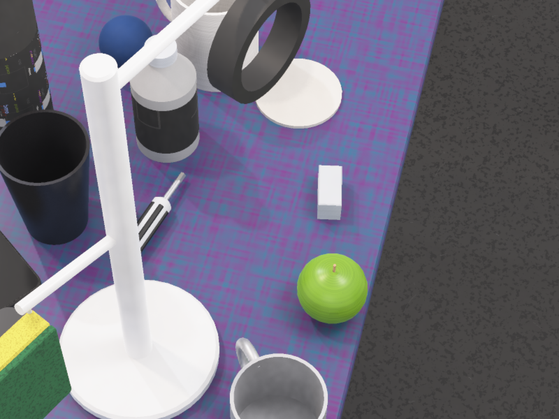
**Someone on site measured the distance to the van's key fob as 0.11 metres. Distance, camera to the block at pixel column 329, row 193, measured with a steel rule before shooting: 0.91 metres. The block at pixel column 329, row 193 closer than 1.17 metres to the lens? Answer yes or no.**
yes

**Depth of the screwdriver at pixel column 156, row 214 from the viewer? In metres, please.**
The camera is 0.9 metres from the screwdriver at pixel column 156, row 214.

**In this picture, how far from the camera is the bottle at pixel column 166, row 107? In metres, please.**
Depth: 0.89 metres.

